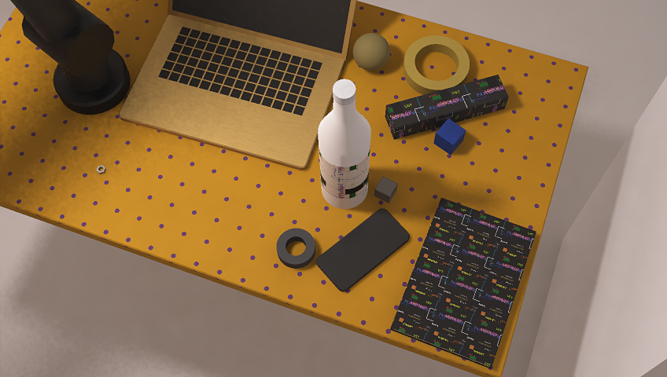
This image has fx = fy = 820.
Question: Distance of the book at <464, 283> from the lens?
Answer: ~126 cm

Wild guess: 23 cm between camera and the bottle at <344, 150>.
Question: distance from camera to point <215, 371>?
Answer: ~195 cm

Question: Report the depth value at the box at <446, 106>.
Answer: ~136.3 cm

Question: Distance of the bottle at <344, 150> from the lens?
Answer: ~115.6 cm

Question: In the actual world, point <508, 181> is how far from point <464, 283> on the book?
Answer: ~19.9 cm

